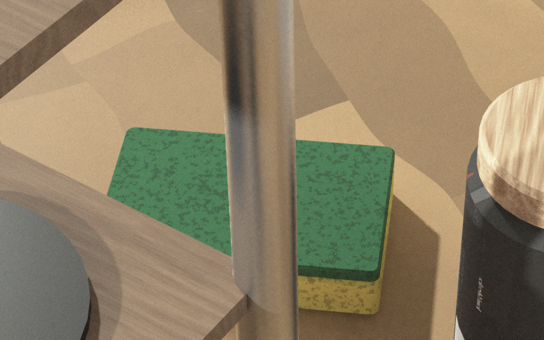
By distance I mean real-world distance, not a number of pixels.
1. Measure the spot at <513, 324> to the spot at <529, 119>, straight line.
6.8 cm
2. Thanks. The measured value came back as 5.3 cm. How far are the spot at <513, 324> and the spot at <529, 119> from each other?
5.3 cm
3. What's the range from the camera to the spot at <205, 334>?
35.2 cm
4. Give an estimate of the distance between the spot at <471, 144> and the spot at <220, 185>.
9.5 cm
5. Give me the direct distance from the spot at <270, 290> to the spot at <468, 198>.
8 cm
